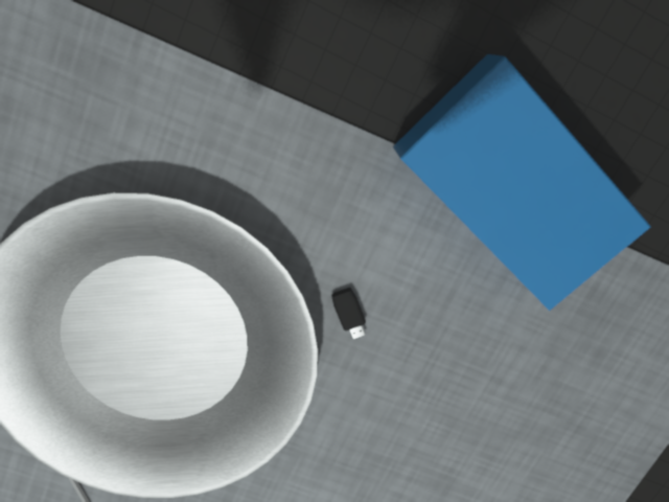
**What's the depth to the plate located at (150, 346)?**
32.8 centimetres

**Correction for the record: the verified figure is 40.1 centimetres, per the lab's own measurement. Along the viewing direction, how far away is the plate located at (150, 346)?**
40.1 centimetres

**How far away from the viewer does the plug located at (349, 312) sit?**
39.3 centimetres

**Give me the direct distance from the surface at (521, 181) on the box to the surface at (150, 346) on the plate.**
25.8 centimetres

